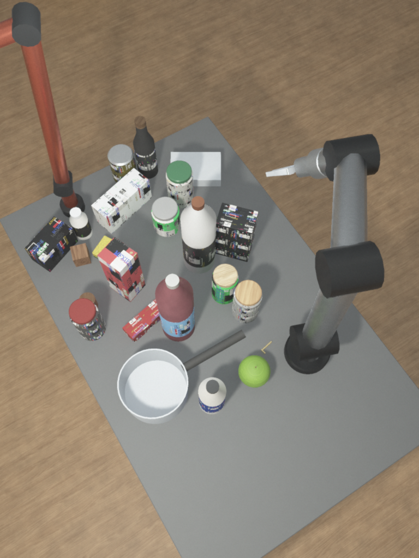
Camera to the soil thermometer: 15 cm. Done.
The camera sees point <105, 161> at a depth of 250.1 cm.
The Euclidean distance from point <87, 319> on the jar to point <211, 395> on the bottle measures 35.2 cm.
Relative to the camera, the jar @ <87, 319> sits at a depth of 133.3 cm.
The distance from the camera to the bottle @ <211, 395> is 125.5 cm.
